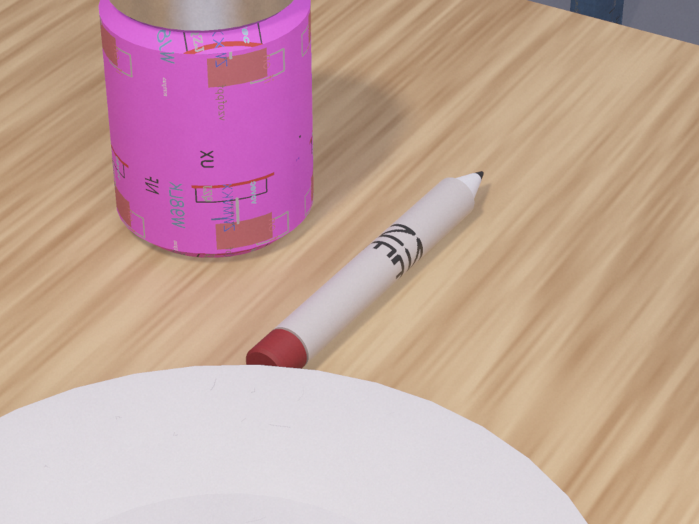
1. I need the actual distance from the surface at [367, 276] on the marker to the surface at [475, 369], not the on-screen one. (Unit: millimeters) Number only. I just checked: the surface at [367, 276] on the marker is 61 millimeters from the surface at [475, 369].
61
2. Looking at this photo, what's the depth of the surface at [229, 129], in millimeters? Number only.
772
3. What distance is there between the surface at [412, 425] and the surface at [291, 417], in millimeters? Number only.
46
